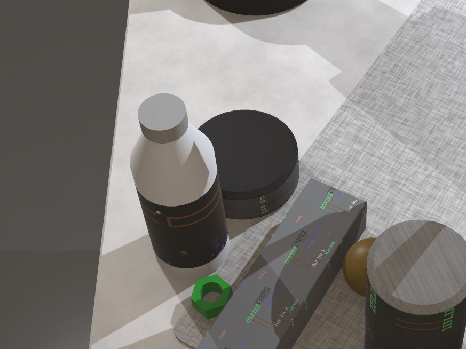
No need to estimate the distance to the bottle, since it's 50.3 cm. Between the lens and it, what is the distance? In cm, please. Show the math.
Distance = 50.3 cm (as stated)
Answer: 50.3 cm
